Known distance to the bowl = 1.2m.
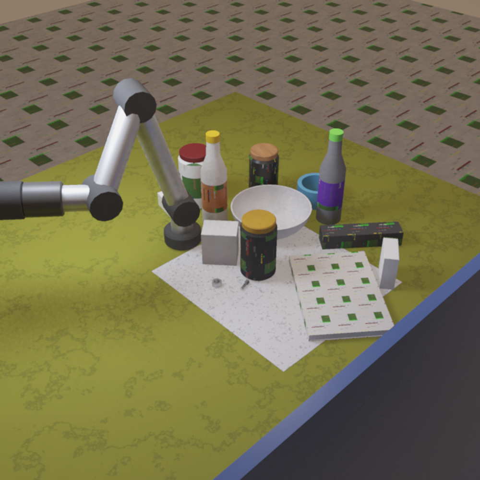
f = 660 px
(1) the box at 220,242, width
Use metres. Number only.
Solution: 0.06
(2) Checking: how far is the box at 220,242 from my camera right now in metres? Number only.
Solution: 1.06
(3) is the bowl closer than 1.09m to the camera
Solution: No
